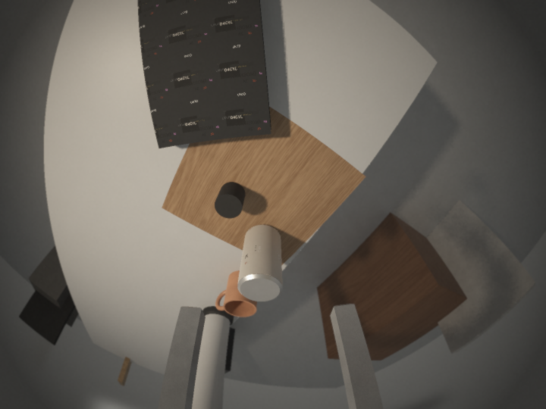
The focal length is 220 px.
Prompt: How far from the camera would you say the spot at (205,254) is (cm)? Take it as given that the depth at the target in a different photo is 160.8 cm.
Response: 43.5

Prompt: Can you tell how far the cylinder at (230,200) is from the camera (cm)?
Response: 31.9

